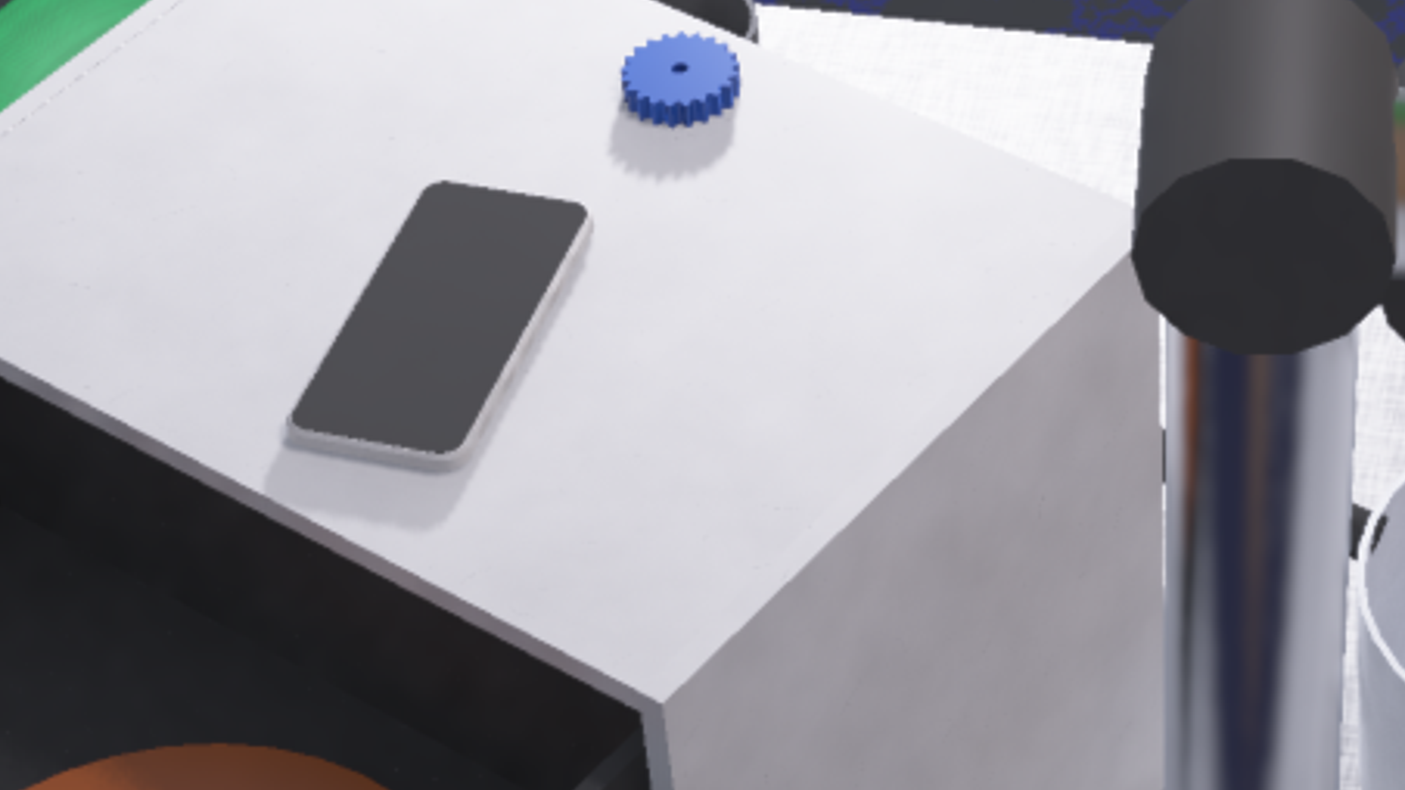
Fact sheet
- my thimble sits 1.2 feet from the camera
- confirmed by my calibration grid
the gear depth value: 5.5 feet
